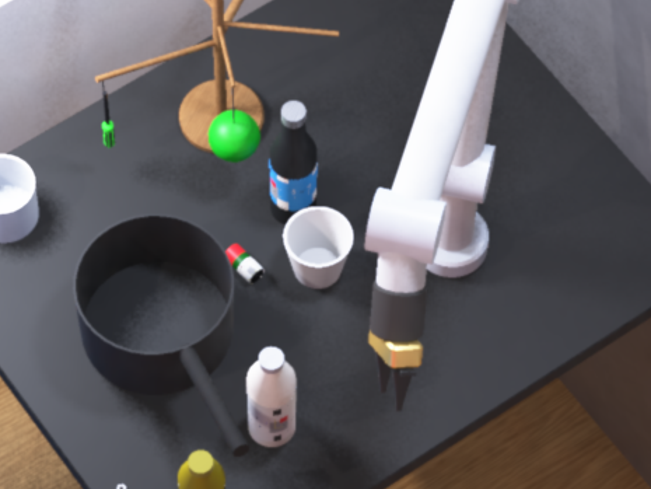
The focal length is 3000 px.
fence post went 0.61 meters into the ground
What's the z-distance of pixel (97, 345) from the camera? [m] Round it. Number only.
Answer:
3.7
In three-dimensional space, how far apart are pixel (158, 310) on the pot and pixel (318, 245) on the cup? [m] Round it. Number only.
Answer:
0.2
